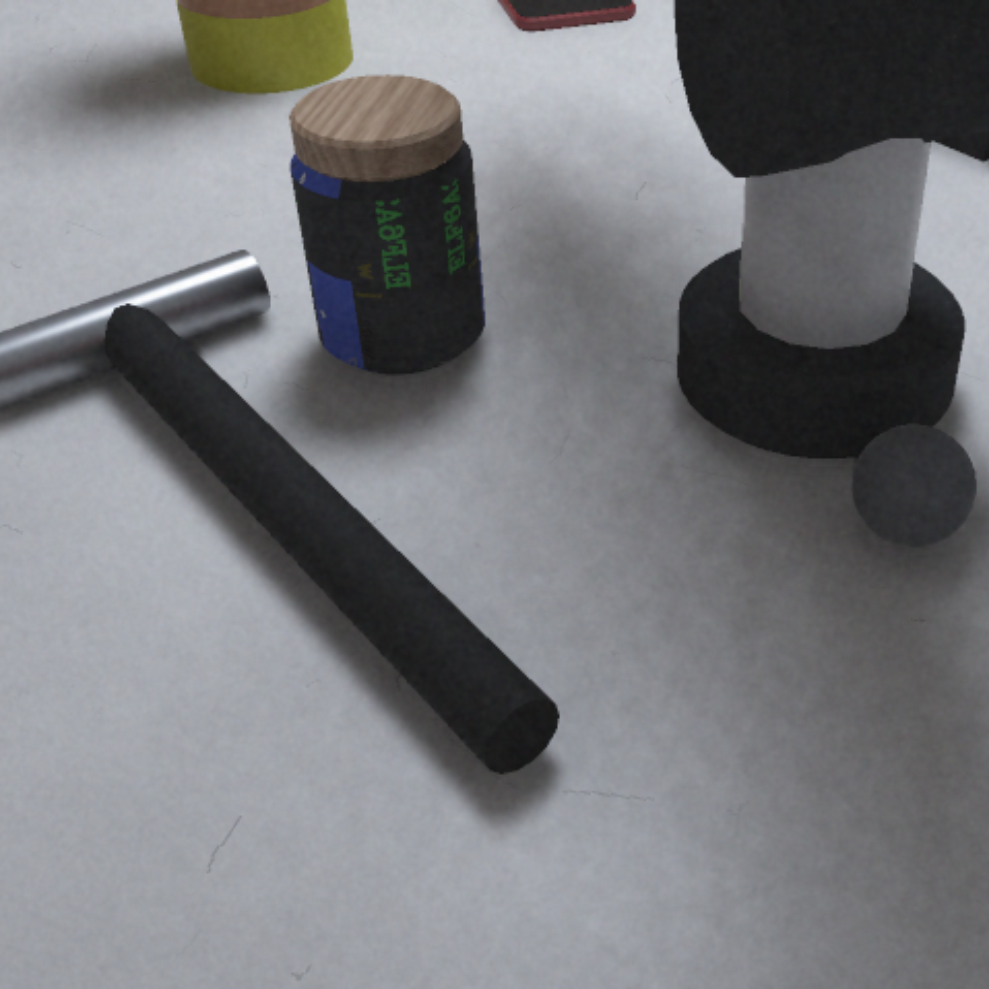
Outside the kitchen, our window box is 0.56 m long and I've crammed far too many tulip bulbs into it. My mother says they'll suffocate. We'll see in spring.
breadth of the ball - 0.039 m
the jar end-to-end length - 0.109 m
